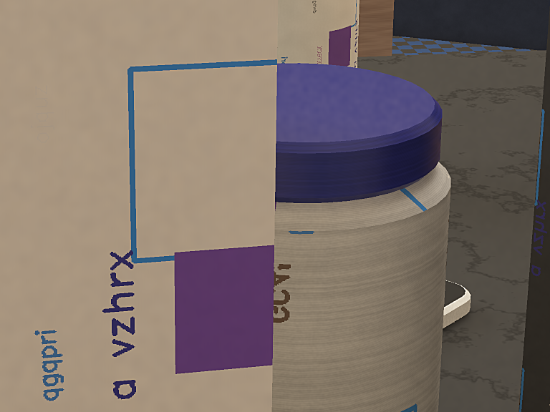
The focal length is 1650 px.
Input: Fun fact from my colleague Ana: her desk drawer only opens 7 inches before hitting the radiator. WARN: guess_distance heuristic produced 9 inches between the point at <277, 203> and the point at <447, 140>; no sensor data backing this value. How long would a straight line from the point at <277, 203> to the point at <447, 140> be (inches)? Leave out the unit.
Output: 16
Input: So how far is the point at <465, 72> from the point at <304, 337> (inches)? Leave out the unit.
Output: 21
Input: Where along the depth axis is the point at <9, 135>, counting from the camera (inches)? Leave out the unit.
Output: 10
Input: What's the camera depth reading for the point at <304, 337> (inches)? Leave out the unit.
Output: 15
